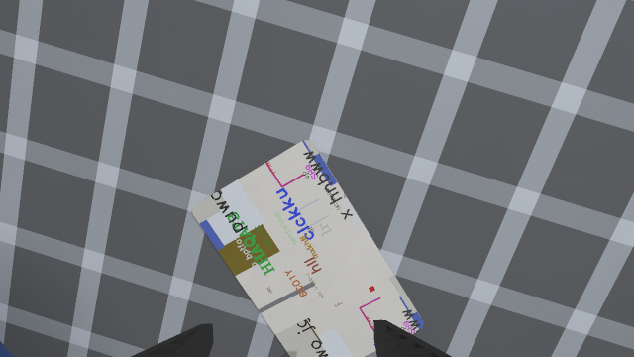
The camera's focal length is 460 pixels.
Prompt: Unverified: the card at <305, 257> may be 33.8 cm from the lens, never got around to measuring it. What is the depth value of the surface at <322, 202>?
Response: 16.8 cm

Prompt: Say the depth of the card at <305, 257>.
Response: 17.4 cm

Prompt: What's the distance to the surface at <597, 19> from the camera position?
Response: 14.5 cm

